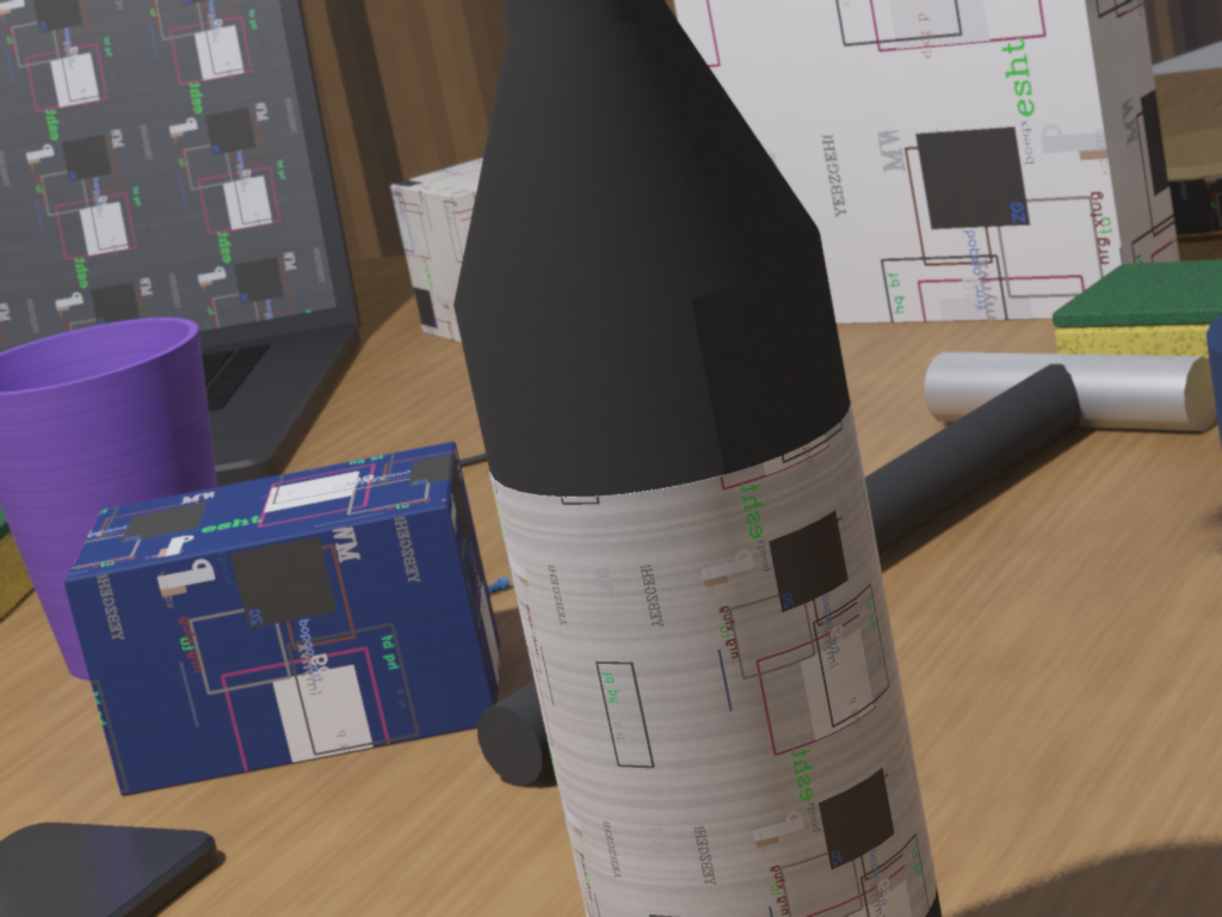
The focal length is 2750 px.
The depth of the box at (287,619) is 32.8 in.
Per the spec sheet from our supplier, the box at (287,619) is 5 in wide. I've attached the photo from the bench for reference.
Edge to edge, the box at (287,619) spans 5 in.
